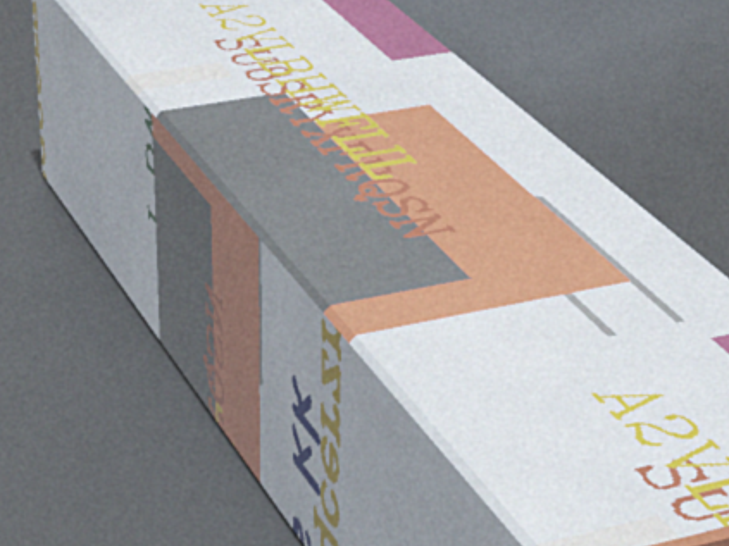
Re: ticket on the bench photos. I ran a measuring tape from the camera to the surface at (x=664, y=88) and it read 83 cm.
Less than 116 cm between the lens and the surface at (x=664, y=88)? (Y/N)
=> Y
